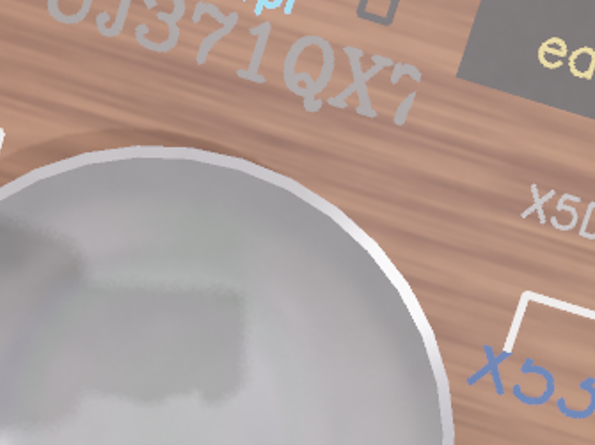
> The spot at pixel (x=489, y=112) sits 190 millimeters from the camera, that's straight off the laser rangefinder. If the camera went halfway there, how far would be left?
95 millimeters.
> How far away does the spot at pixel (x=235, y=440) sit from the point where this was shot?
Around 187 millimeters.
